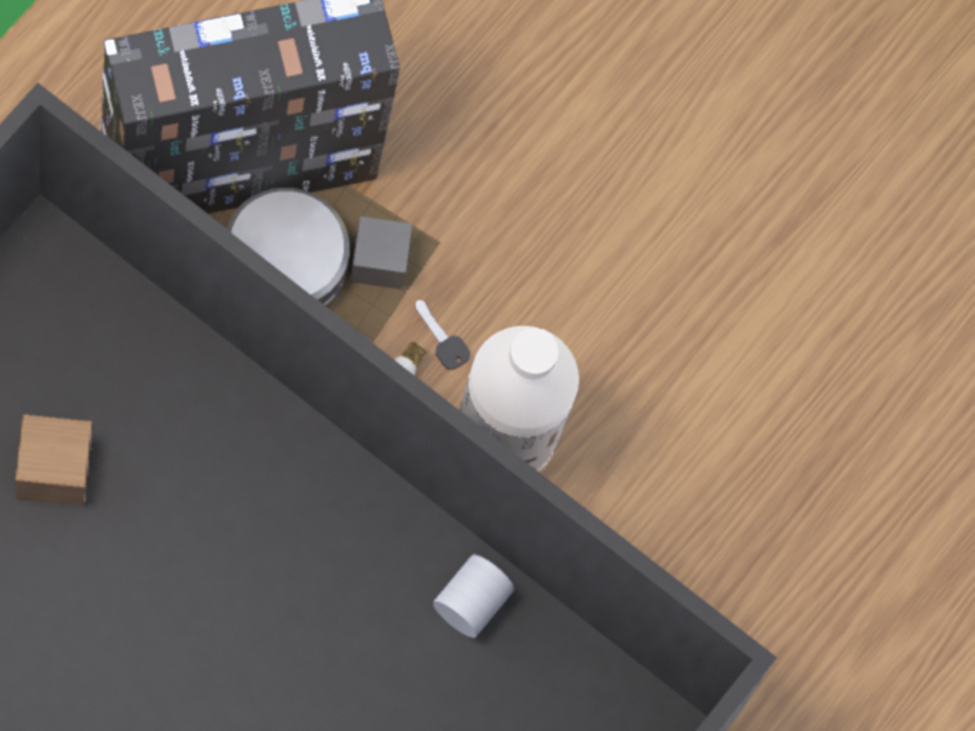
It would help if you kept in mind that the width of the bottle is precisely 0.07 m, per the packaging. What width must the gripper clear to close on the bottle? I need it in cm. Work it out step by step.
Physical size ≈ 7.0 cm (given)
There's nothing to calculate: the width is 7.0 cm.
